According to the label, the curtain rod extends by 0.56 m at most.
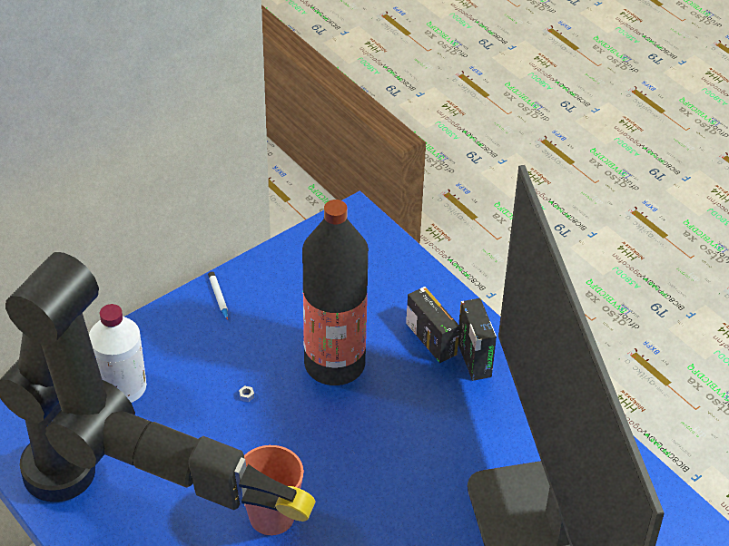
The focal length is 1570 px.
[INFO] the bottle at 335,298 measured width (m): 0.09
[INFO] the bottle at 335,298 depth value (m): 2.09
